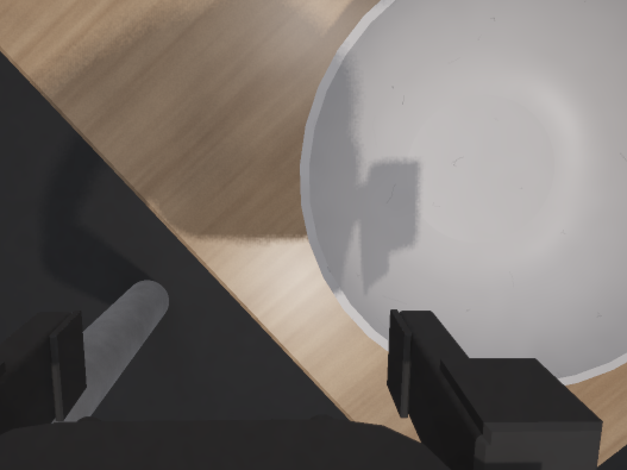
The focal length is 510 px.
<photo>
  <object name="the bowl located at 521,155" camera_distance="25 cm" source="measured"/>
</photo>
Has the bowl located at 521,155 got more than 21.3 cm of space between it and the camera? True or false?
true
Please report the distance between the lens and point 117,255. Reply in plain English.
Depth: 127.1 cm.
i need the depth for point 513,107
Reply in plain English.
24.6 cm from the camera.
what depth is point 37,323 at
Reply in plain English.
The depth is 15 cm.
